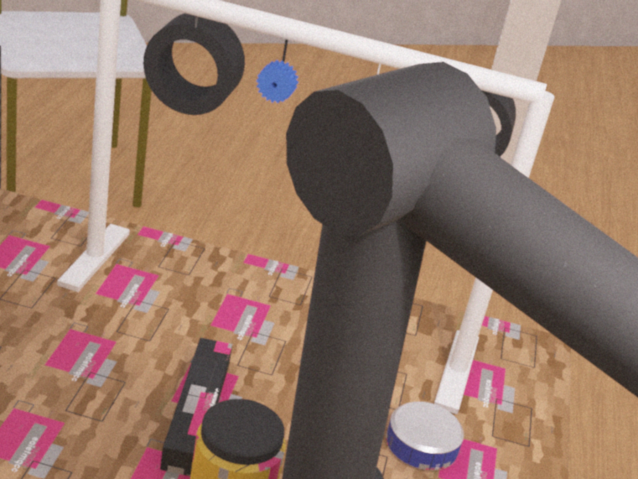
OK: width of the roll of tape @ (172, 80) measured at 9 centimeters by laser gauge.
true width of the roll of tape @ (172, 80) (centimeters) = 9
